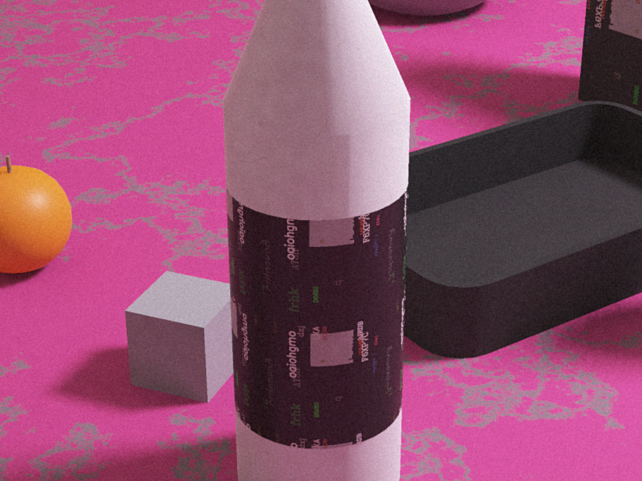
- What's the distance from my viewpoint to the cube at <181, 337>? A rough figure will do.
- ~68 cm
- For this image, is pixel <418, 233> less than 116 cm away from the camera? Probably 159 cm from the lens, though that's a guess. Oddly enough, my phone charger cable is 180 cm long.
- yep
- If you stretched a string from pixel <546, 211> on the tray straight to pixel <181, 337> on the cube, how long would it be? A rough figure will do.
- ~30 cm
